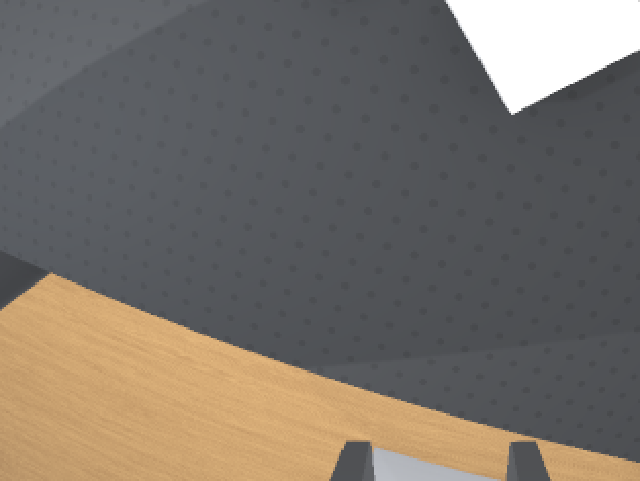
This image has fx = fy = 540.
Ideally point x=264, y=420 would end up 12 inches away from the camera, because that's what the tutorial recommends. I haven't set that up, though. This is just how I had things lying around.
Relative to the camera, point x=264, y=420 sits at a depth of 56 inches.
